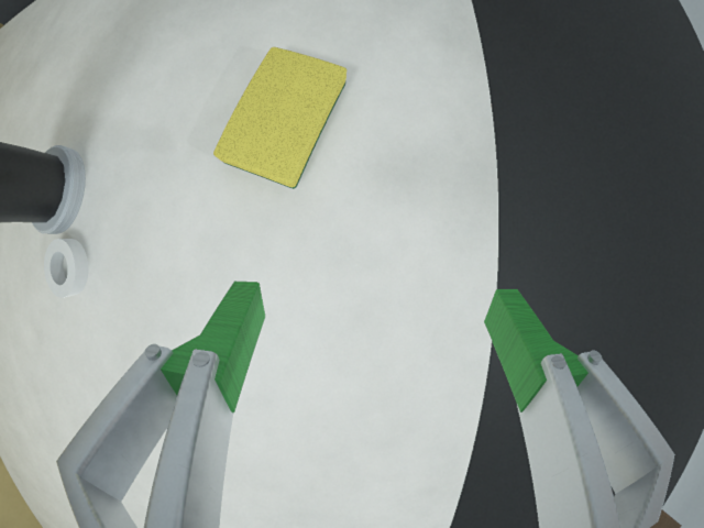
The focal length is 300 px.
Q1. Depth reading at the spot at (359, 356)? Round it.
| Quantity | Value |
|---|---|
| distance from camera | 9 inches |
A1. The camera is 9 inches from the spot at (359, 356).

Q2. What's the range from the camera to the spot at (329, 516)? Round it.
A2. That's 9 inches.

